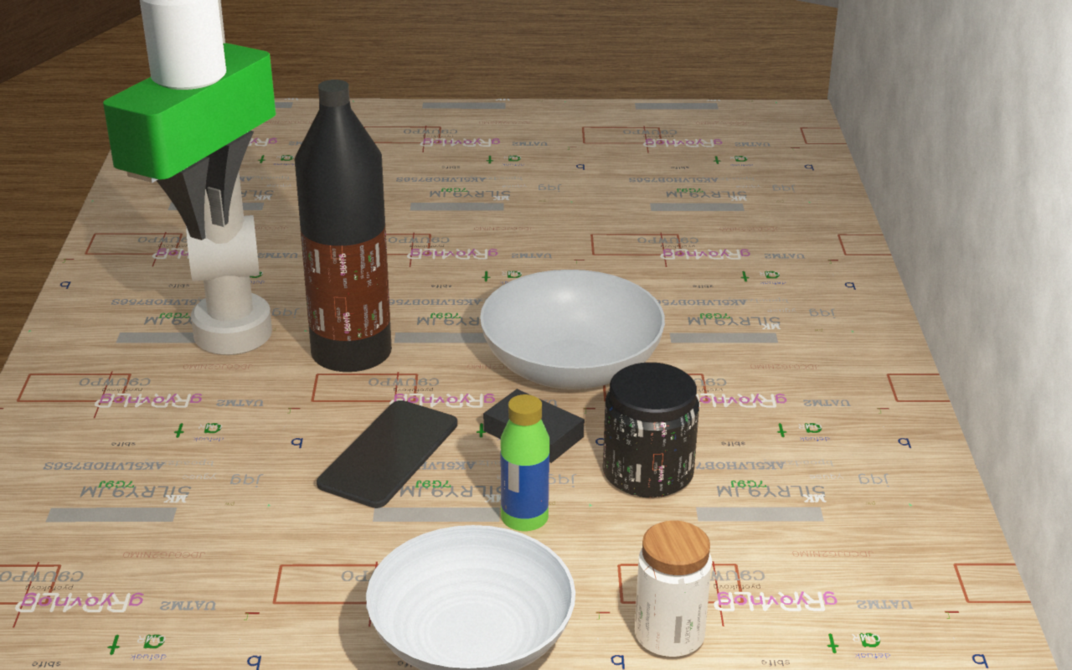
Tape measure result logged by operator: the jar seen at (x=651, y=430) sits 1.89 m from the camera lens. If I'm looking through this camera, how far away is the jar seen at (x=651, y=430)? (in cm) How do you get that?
Distance ≈ 189.0 cm, as given
No estimate is needed, so the answer is 189.0 cm.
